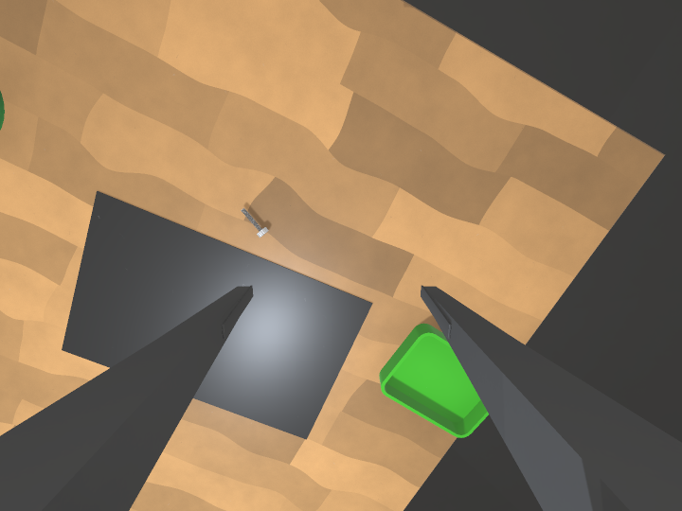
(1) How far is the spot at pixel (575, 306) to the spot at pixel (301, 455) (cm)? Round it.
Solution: About 122 centimetres
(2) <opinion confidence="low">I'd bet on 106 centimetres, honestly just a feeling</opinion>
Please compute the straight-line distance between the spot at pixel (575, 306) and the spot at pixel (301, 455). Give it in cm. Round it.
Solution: About 122 centimetres
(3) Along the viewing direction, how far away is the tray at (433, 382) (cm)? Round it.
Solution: About 37 centimetres
